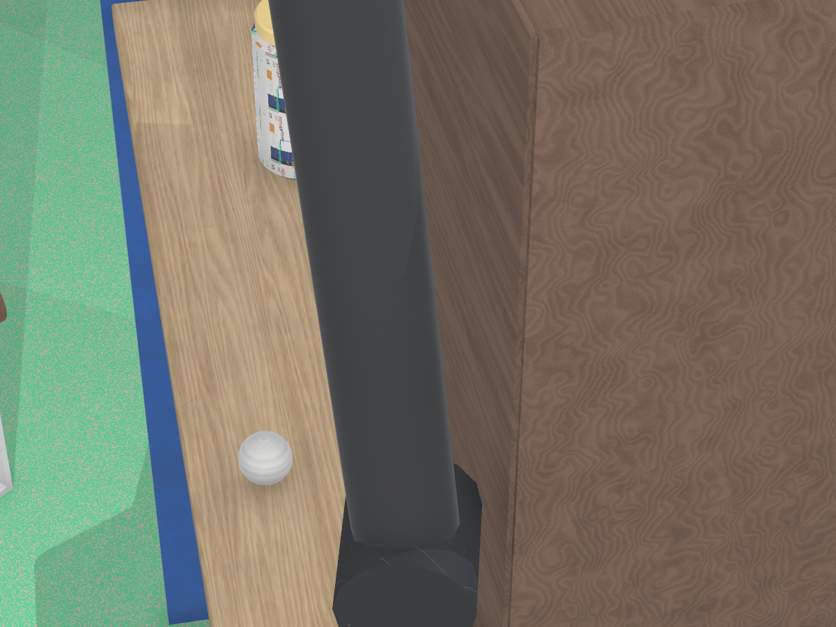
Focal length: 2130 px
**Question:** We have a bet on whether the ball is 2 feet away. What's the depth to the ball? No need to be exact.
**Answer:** approx. 5 feet

